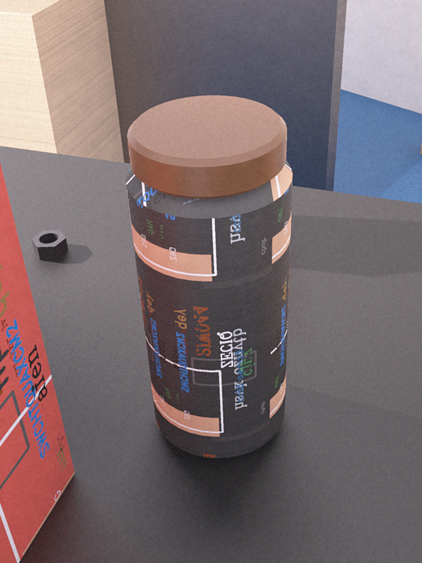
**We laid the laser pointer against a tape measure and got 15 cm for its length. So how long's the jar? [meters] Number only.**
0.153

